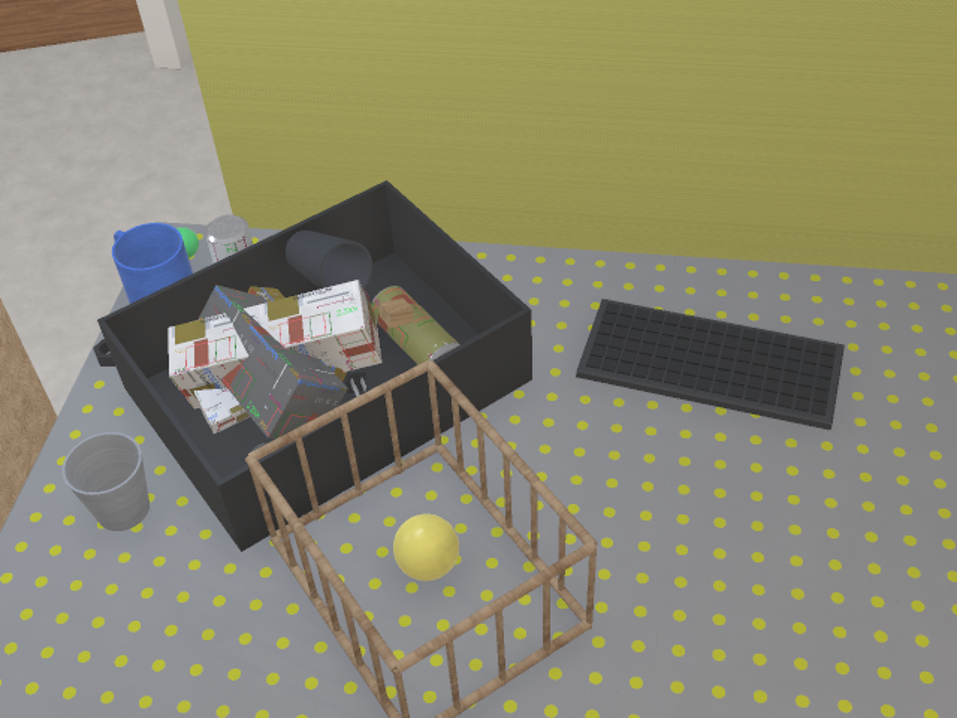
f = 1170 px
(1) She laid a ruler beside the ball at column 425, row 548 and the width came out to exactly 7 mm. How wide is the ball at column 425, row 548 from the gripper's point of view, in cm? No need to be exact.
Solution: I think there's been a mix-up: it looks like 7 centimetres, not 7 mm.
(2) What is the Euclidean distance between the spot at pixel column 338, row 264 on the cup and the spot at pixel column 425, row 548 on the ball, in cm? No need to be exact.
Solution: 42 centimetres
